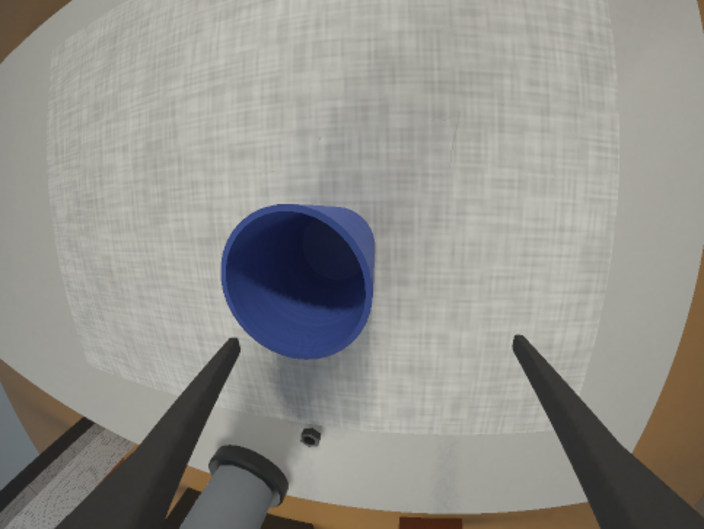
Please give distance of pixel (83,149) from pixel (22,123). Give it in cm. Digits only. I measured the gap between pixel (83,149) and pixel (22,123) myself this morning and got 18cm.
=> 18
